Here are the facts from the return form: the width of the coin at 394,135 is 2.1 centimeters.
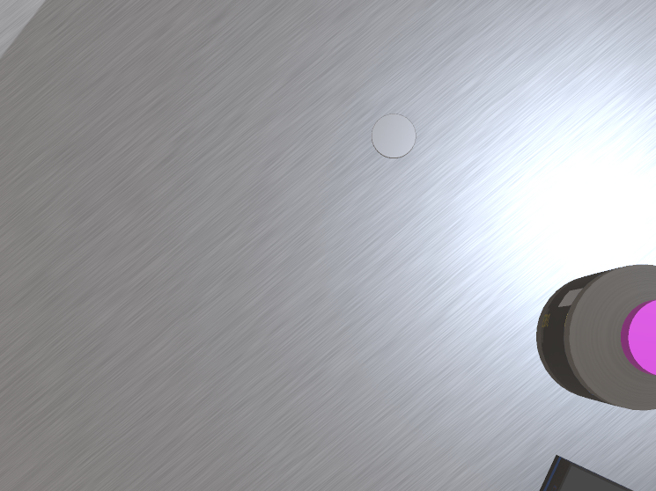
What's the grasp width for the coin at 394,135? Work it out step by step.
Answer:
True size ≈ 2.1 cm, as given
Answer: 2.1 cm
